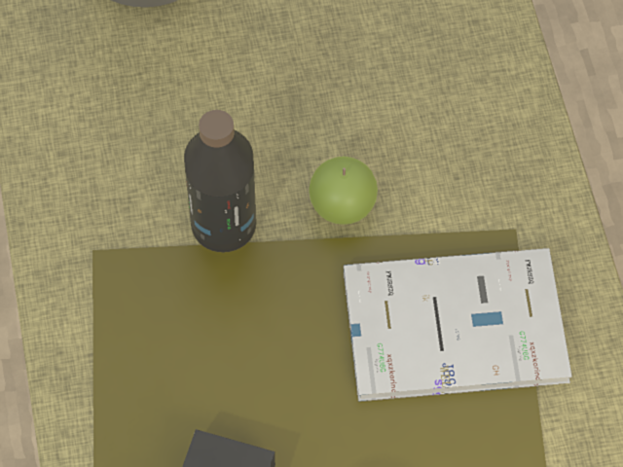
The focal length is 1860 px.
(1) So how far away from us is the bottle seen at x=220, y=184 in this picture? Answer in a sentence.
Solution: The camera is 162 centimeters from the bottle seen at x=220, y=184.
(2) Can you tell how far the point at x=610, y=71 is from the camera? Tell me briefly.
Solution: Close to 270 centimeters.
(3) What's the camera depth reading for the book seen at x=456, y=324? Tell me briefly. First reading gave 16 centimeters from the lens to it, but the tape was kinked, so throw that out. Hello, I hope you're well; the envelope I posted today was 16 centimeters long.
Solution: Roughly 168 centimeters.
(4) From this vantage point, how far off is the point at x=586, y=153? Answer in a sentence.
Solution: That's 264 centimeters.
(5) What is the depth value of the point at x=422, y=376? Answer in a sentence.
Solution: Its depth is about 165 centimeters.
